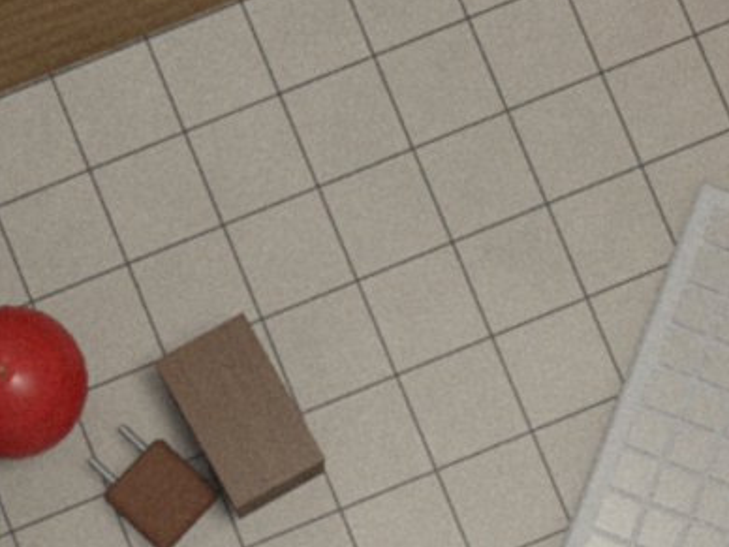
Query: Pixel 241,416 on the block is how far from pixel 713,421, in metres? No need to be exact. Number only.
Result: 0.2
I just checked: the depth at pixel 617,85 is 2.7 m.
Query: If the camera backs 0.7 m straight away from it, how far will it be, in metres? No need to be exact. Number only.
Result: 3.4
